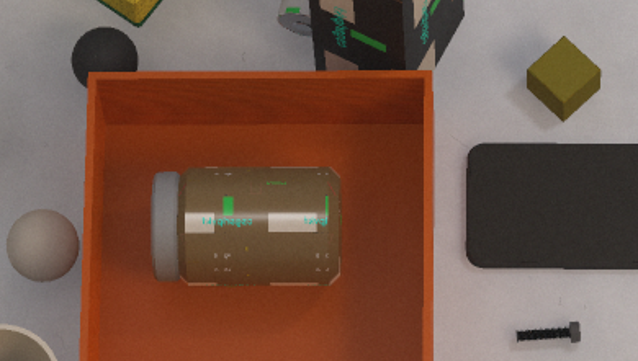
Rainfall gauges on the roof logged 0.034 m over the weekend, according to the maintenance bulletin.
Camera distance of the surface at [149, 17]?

2.92 m

